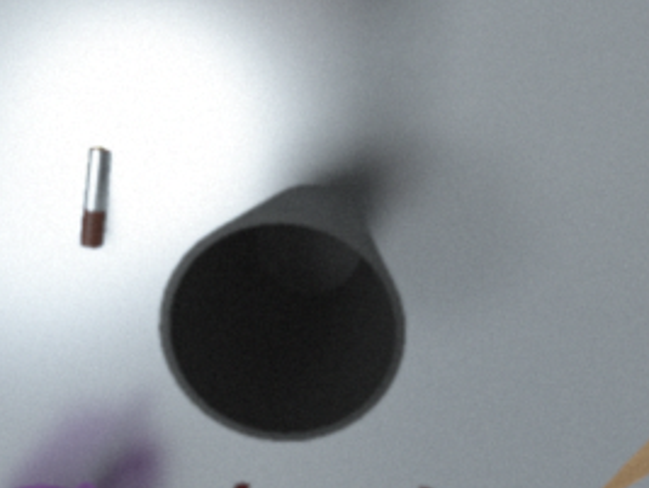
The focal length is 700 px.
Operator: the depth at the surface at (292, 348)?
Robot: It's about 0.272m away.
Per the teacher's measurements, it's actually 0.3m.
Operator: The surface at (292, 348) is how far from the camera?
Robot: You said it's 0.3m.
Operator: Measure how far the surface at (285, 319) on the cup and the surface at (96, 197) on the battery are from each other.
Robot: Straight line: 0.107m.
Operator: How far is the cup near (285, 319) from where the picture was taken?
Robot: 0.323m.
